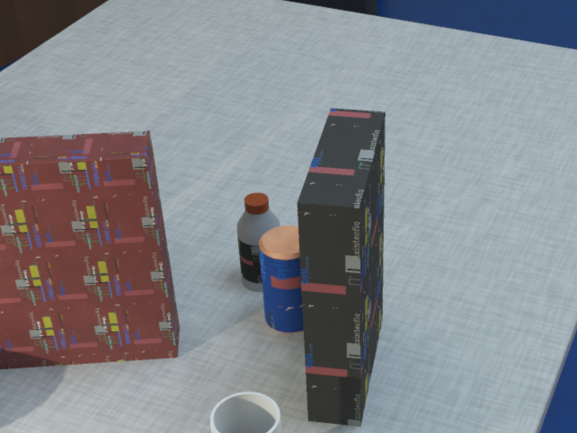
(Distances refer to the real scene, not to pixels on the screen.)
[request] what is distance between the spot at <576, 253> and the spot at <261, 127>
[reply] 56.9 centimetres
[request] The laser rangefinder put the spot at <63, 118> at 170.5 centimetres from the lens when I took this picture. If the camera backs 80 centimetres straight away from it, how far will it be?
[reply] 250.5 centimetres
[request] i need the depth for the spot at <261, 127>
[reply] 165.6 centimetres
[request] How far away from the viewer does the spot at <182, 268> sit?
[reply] 135.5 centimetres
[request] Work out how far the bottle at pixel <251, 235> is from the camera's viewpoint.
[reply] 125.6 centimetres
